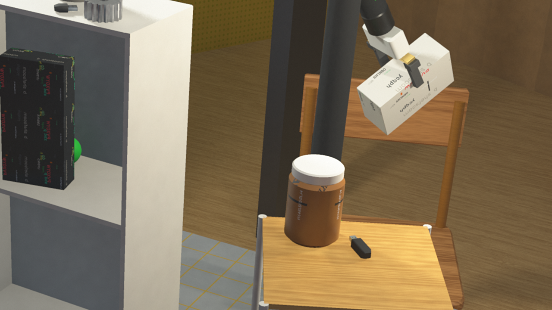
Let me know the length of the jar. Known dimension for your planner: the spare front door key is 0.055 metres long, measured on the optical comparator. The true length of the jar, not its pixel size, is 0.12 metres.
